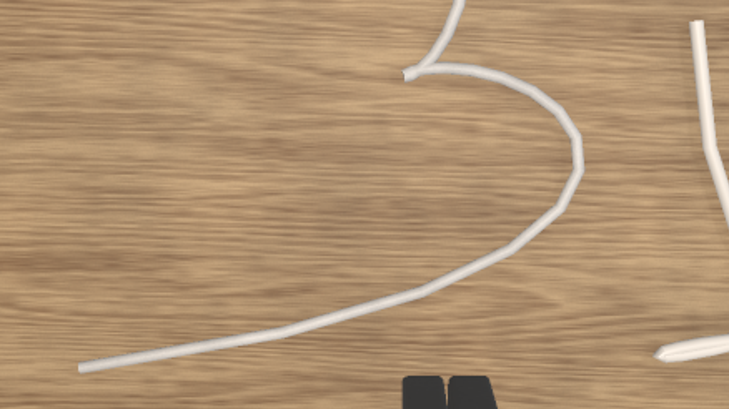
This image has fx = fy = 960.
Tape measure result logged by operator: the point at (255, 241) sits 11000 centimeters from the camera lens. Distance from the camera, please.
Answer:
That 11000 centimeters doesn't fit this picture. I'd estimate 43.1 centimeters.
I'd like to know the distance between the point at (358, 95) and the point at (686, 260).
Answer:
Approx. 16.4 centimeters
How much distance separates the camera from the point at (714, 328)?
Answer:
Approx. 43.2 centimeters
